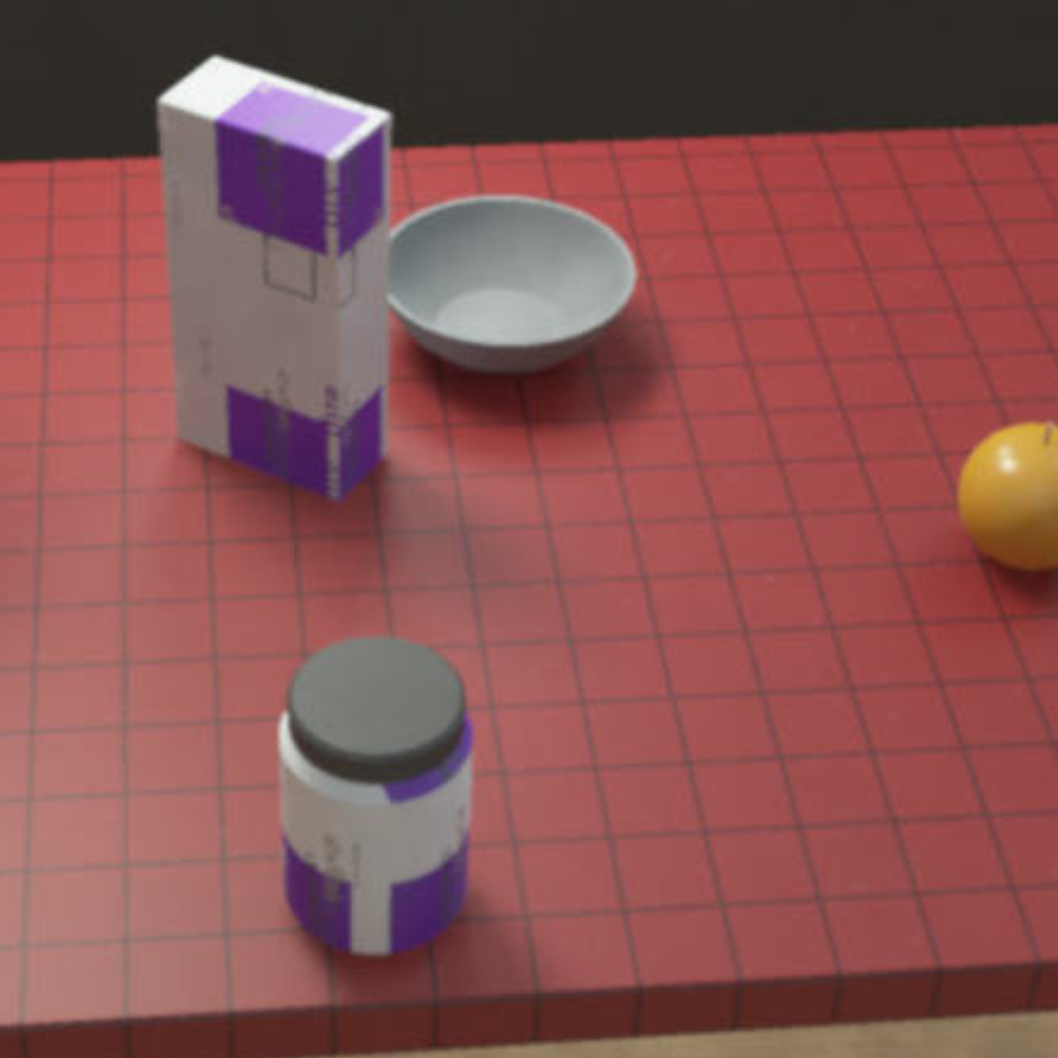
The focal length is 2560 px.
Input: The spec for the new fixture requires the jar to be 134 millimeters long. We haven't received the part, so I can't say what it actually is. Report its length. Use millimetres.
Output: ~115 millimeters
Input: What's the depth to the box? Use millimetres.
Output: ~1074 millimeters
